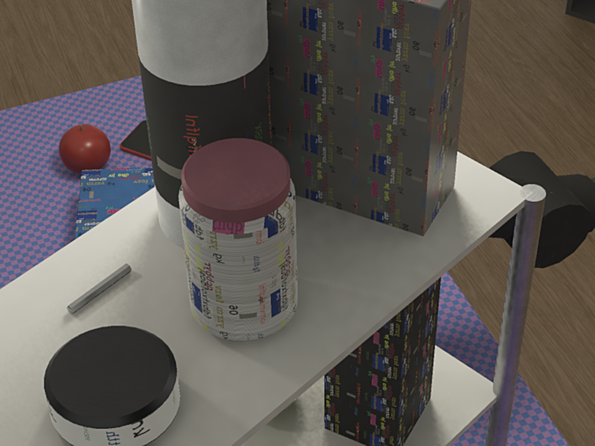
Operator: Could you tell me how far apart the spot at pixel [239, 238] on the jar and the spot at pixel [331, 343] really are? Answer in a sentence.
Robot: A straight line from the spot at pixel [239, 238] on the jar to the spot at pixel [331, 343] would be 4.6in long.
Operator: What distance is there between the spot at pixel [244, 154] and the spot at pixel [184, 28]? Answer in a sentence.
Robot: The straight-line distance between the spot at pixel [244, 154] and the spot at pixel [184, 28] is 3.5in.
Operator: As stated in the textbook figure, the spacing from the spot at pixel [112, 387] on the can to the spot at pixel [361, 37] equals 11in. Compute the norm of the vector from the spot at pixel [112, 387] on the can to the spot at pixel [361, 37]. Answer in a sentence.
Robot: The 3D distance between the spot at pixel [112, 387] on the can and the spot at pixel [361, 37] comes to 11in.
